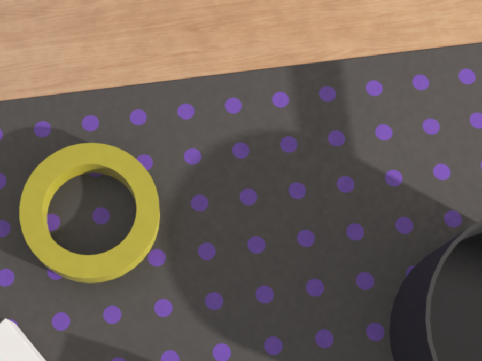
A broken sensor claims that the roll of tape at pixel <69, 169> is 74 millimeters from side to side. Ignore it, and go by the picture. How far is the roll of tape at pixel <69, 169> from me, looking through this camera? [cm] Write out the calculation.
Real size ≈ 11.2 cm
Edge pixels: (41, 261), (140, 162)
Apparent size = √((140 - 41)² + (261 - 162)²) = 140 px
Focal length ≈ 740 px
Distance from the camera = focal length × real size / apparent size = 740 × 11.2 / 140 = 59.2 cm
